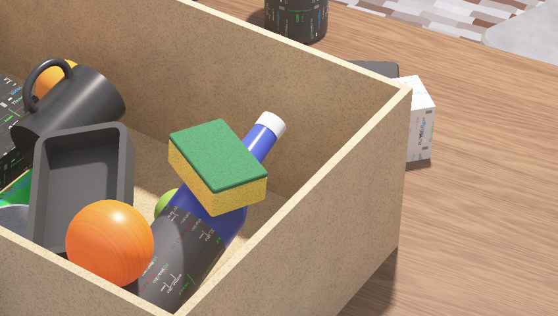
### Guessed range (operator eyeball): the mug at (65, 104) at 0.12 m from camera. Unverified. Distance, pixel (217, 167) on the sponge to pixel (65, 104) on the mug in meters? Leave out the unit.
0.24

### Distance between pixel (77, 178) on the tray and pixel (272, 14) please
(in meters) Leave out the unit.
0.48

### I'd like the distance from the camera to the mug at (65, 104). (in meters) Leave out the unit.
1.5

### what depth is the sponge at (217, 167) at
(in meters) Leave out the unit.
1.34

